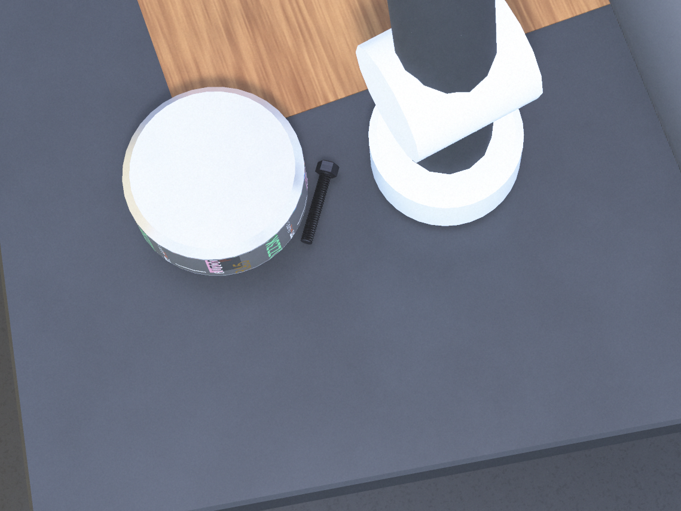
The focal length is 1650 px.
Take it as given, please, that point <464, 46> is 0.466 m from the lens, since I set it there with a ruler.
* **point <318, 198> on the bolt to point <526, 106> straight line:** 0.081 m
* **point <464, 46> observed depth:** 0.466 m
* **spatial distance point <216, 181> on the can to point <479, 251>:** 0.094 m
